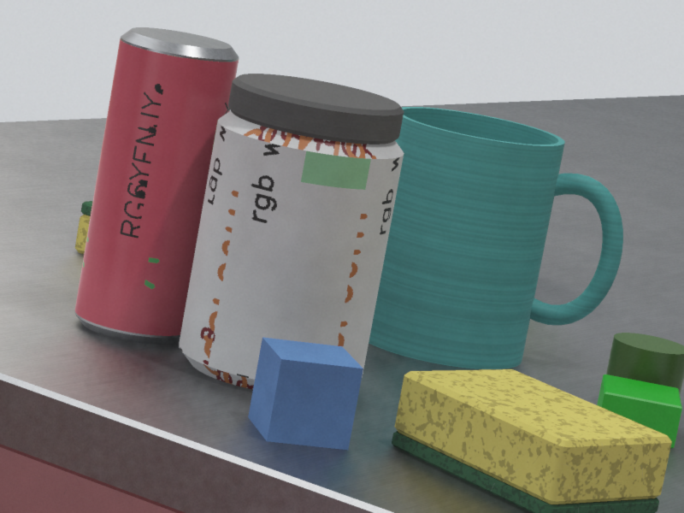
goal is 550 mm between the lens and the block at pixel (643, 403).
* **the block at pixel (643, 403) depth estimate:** 1249 mm
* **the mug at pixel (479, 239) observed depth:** 1323 mm
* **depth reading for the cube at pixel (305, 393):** 1141 mm
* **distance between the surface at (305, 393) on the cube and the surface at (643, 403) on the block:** 182 mm
